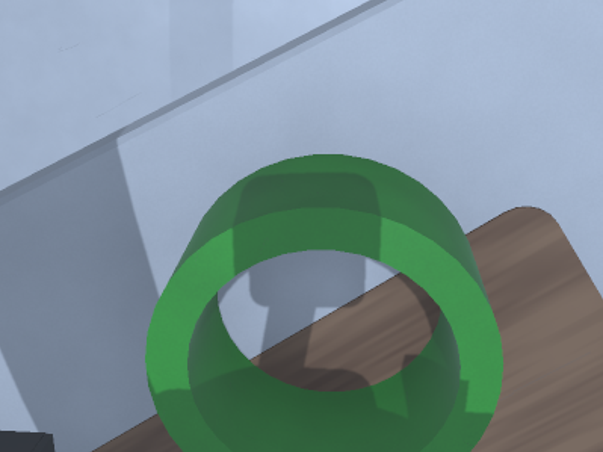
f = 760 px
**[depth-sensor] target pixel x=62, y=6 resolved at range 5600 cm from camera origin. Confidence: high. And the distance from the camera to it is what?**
About 90.6 cm, going by the photo. Is 5600 cm a typo?

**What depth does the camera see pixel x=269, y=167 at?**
~23.5 cm

